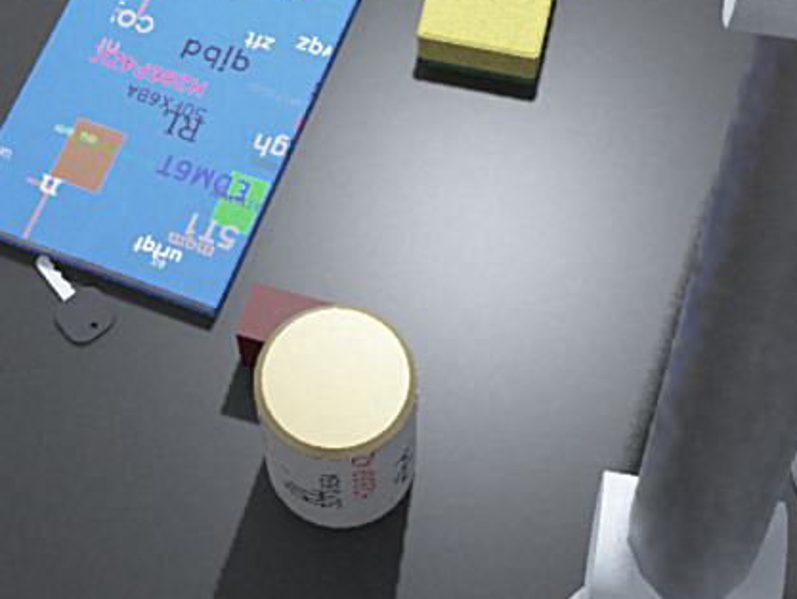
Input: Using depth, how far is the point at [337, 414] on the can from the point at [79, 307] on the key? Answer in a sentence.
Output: From the point at [337, 414] on the can to the point at [79, 307] on the key it is 19.9 cm.
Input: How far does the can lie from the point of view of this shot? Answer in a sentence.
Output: The distance between the lens and the can is 89.4 cm.
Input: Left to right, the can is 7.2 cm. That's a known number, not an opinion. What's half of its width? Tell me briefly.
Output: That would be 3.6 cm.
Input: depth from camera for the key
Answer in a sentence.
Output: The range from the camera to the key is 106.8 cm.
